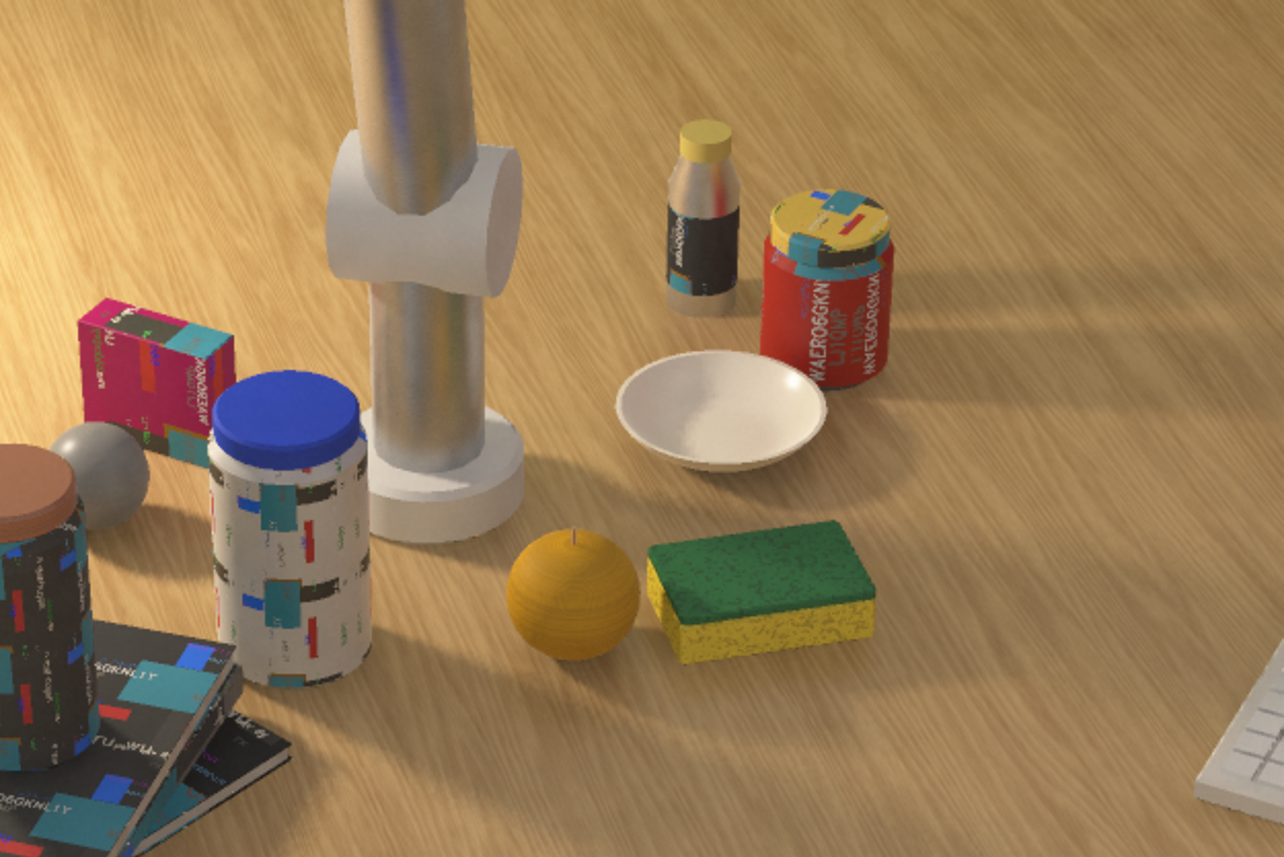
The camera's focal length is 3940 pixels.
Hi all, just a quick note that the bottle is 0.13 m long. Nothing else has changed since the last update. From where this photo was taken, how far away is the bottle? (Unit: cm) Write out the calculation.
Physical size ~ 13.0 cm (your figure)
Opposite edges: (700, 317), (706, 120)
Size in the image = sqrt((706 - 700)**2 + (317 - 120)**2) = 197 px
Depth = focal length * physical size / size in the image = 3940 * 13.0 / 197 = 260.0 cm
